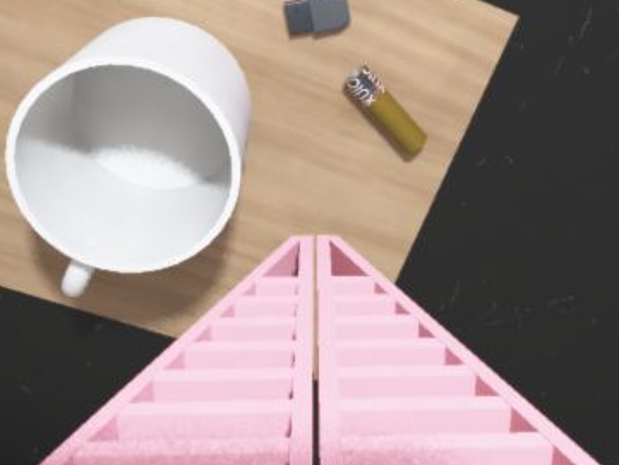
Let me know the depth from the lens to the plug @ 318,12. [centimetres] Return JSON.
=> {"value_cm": 37}
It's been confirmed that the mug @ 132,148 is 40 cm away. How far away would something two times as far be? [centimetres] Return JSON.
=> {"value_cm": 80}
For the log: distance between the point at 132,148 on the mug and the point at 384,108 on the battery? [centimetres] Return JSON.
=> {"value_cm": 13}
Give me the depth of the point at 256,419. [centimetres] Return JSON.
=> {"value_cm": 8}
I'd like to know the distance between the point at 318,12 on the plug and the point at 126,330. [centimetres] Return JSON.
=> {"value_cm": 21}
